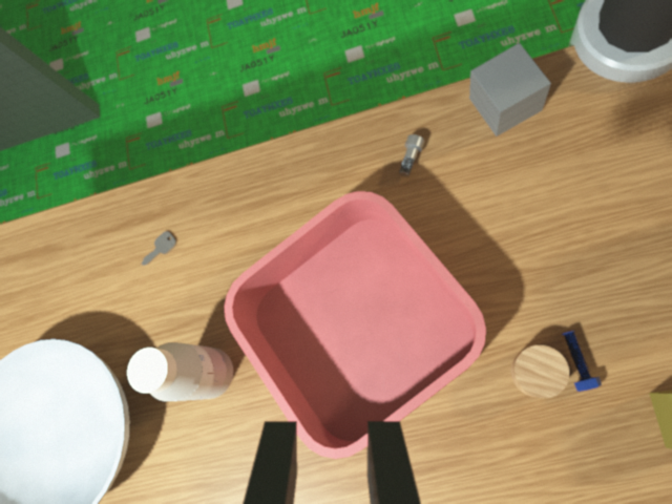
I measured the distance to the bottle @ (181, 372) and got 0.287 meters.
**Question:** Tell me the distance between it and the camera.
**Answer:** 0.287 meters

